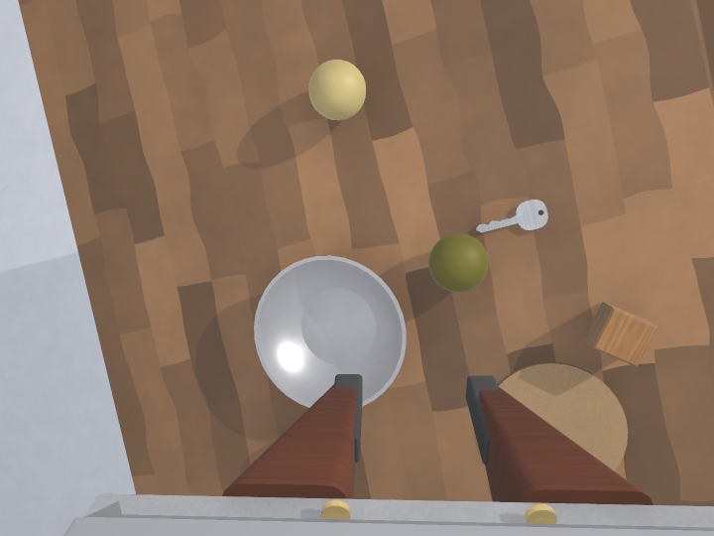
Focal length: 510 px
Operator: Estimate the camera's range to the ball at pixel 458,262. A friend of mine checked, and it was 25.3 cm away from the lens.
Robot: 25.3 cm
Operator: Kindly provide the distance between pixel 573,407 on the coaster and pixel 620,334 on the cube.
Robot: 5.2 cm
